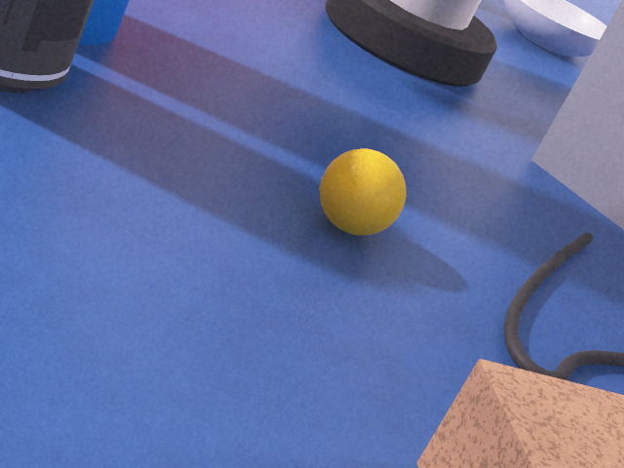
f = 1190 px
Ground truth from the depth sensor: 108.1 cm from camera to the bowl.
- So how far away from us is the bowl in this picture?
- 108.1 cm
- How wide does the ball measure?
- ~4.1 cm
